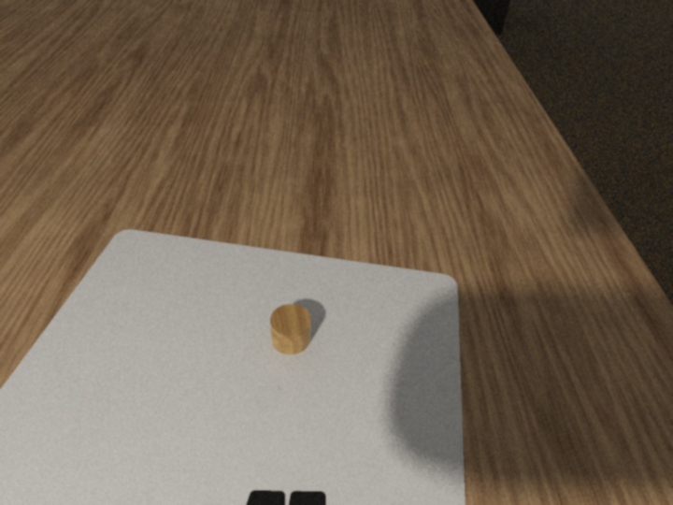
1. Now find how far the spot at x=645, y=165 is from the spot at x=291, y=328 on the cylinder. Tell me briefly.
About 194.9 cm.
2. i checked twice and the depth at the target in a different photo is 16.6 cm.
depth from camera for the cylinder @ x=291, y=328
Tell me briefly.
I'd estimate 31.1 cm.
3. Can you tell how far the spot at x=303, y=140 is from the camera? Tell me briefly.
Depth: 51.8 cm.
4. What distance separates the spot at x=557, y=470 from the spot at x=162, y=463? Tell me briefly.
roughly 21.7 cm
